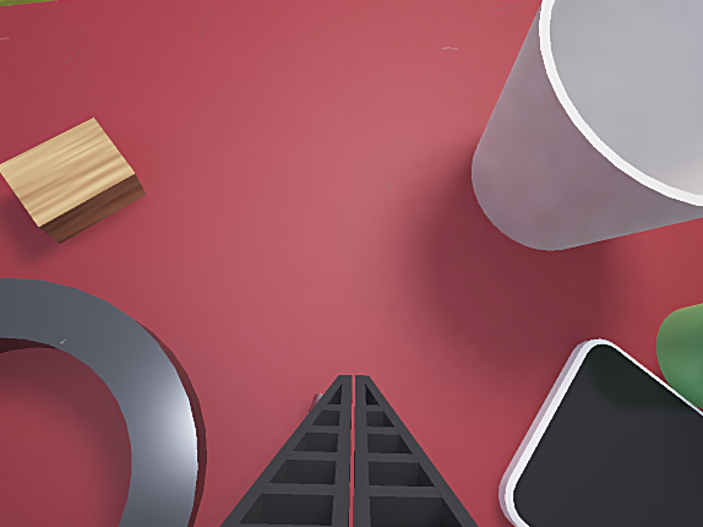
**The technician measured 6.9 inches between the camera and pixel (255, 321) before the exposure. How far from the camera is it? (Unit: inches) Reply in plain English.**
6.9 inches.

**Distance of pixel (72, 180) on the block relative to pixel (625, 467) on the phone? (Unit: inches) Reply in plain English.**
I get 8.5 inches.

